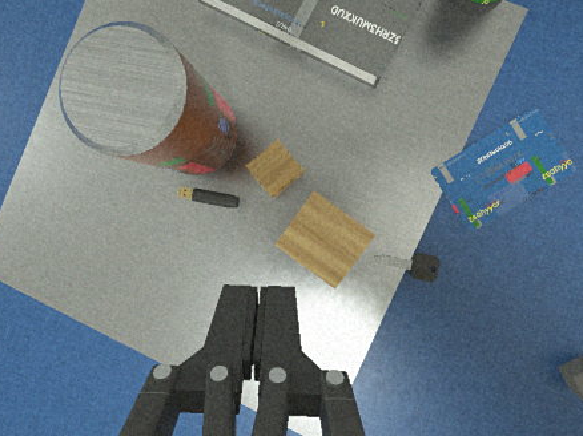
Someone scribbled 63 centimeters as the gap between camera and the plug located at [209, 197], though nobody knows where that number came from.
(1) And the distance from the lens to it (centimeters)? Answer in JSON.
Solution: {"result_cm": 29.6}
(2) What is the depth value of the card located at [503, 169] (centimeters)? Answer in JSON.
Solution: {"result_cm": 29.1}
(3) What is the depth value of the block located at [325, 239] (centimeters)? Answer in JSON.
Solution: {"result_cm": 24.9}
